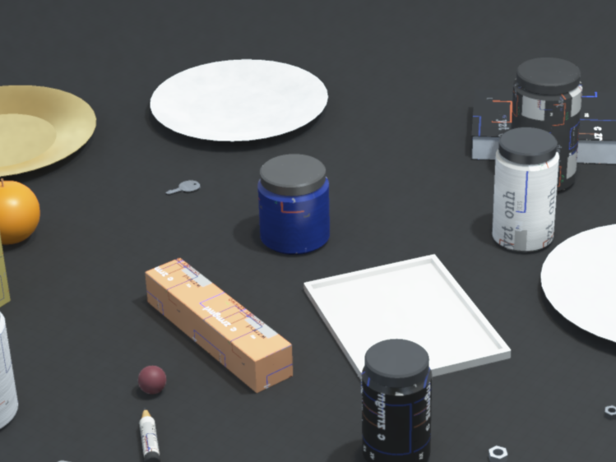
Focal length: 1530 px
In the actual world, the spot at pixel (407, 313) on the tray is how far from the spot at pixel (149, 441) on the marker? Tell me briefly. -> About 0.35 meters, straight-line.
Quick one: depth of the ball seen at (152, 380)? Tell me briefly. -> Its depth is about 1.56 meters.
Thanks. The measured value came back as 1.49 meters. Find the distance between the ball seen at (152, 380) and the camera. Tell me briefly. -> 1.49 meters.
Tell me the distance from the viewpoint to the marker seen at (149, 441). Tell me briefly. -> The camera is 1.42 meters from the marker seen at (149, 441).
